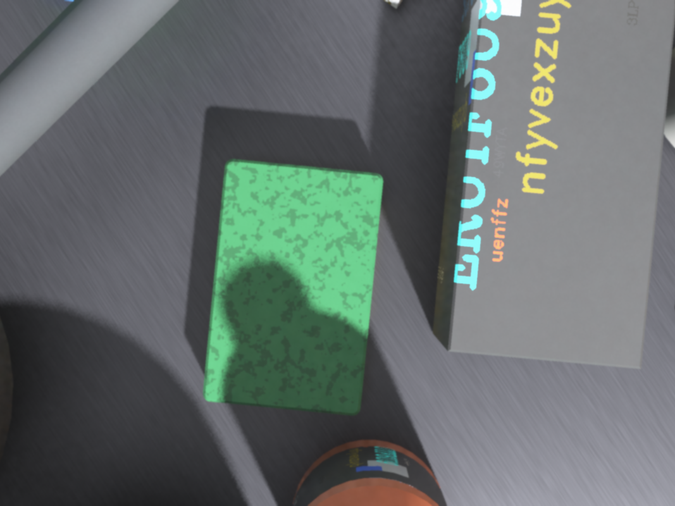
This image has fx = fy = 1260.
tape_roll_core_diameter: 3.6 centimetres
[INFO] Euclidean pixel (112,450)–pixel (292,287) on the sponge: 9.9 centimetres
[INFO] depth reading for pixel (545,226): 41.2 centimetres
